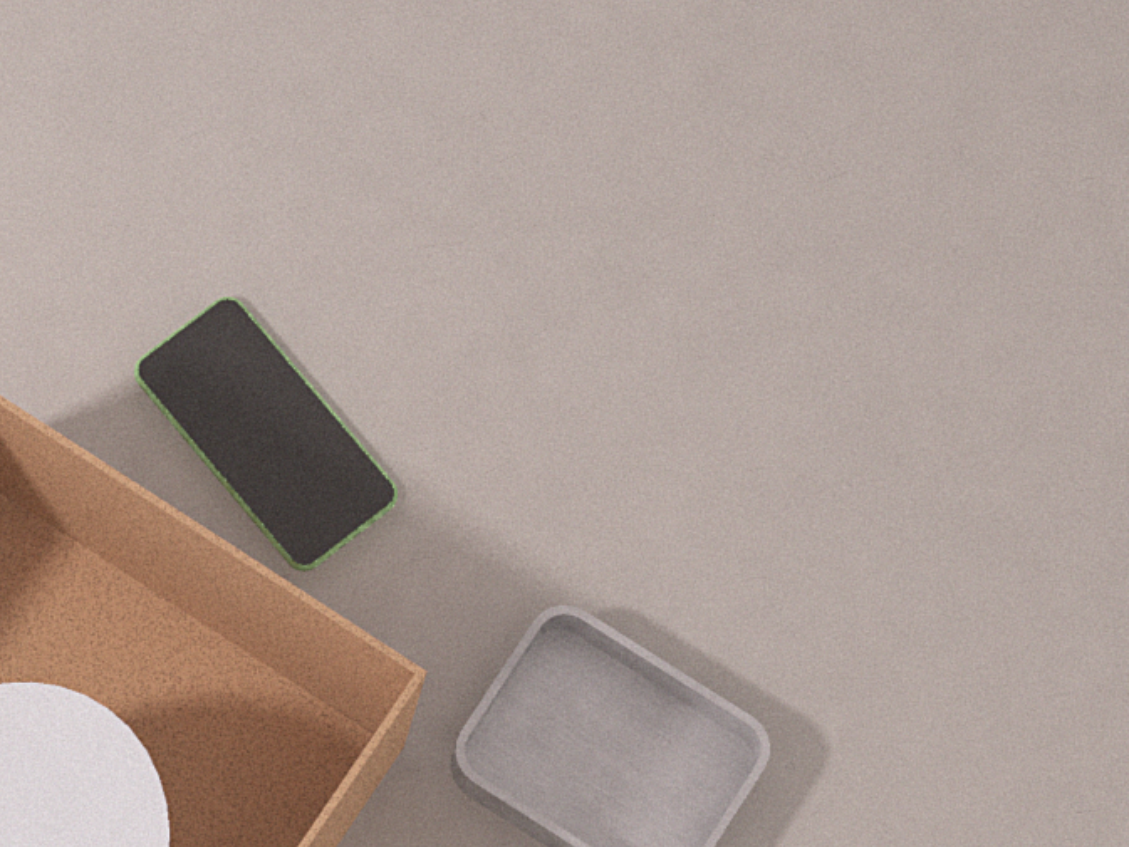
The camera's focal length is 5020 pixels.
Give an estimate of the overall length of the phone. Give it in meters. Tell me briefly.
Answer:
About 0.16 m, I think.
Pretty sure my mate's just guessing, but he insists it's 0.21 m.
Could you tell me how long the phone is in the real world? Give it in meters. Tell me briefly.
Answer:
I'd say 0.16 m.
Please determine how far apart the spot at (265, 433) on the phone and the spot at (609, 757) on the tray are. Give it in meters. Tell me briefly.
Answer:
Estimated: 0.27 m.
